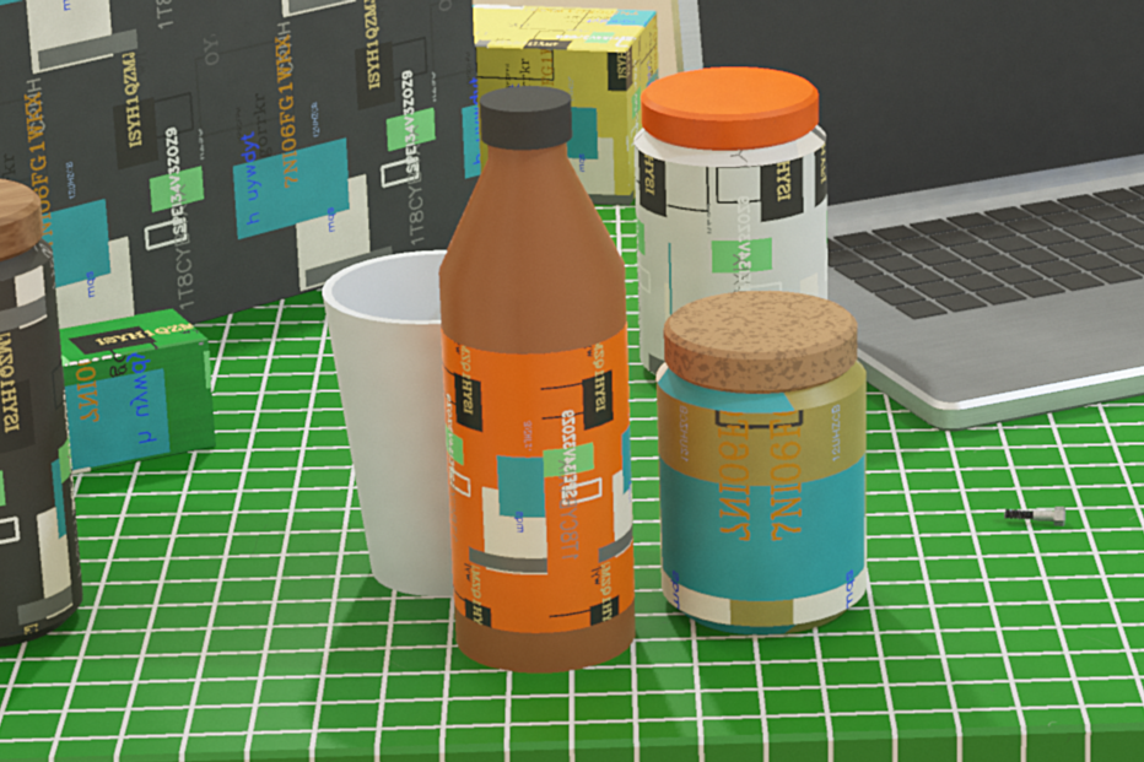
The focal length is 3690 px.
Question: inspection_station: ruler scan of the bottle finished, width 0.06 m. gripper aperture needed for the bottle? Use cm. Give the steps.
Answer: Actual size = 6.0 cm (as stated)
There's nothing to calculate: the width is 6.0 cm.
